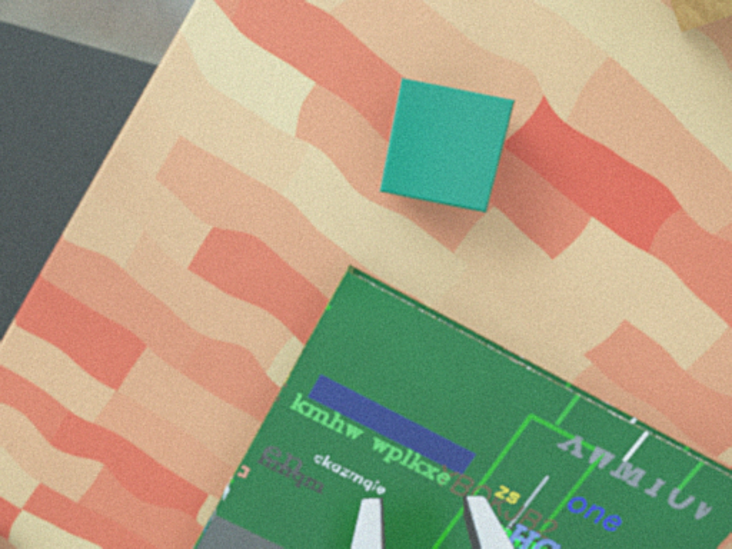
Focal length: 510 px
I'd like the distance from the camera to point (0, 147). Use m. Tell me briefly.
It's roughly 1.102 meters from the lens.
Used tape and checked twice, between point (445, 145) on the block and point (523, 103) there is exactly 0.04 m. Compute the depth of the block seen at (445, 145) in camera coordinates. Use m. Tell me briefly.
The depth is 0.129 meters.
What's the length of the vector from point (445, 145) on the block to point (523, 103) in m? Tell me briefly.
The stated value is 0.04 meters.
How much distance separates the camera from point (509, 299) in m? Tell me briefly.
The camera is 0.169 meters from point (509, 299).
